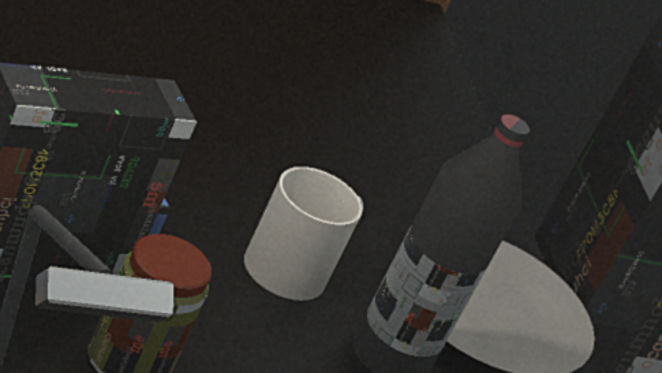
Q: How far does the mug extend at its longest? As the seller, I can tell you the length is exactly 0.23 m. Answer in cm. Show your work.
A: True size ≈ 23.0 cm (as stated)
So the length is 23.0 cm.
